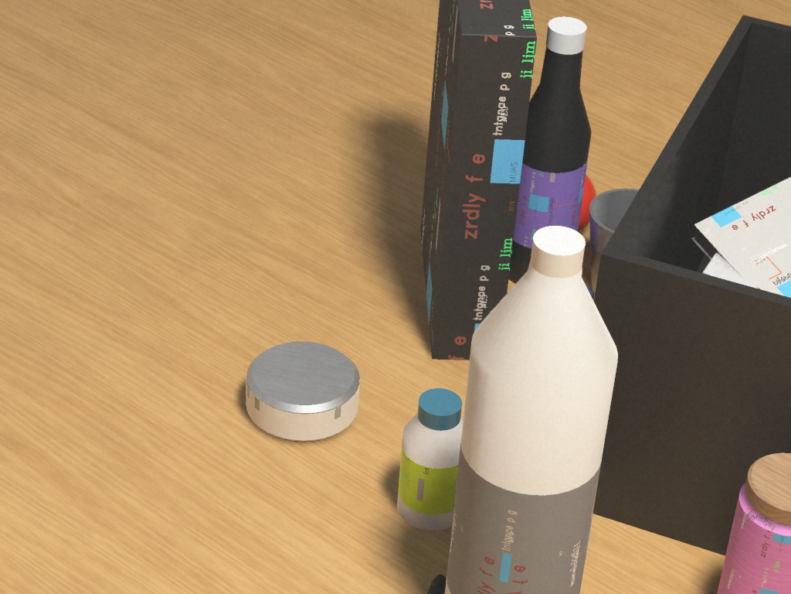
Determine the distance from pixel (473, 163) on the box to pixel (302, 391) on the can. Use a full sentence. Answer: Measured in 3D, the distance from pixel (473, 163) on the box to pixel (302, 391) on the can is 0.21 metres.
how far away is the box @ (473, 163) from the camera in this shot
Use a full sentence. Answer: The distance from the camera to the box @ (473, 163) is 1.4 metres.
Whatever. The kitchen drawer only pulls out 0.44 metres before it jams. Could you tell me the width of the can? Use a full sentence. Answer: The physical width of the can comes out to 0.08 metres.
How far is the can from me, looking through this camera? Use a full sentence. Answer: The can sits 1.4 metres from the camera.
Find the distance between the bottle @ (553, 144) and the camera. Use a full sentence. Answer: The bottle @ (553, 144) has a depth from the camera of 1.51 metres.
